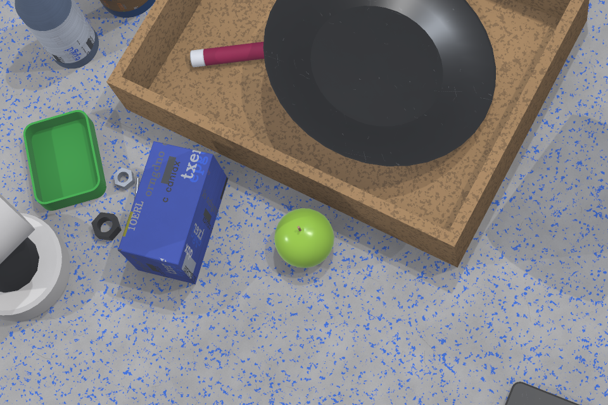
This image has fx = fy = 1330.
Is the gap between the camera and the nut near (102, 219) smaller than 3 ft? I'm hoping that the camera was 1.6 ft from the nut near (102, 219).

no

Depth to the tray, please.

4.7 ft

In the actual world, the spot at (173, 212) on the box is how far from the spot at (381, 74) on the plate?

0.9 ft

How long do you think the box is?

0.4 ft

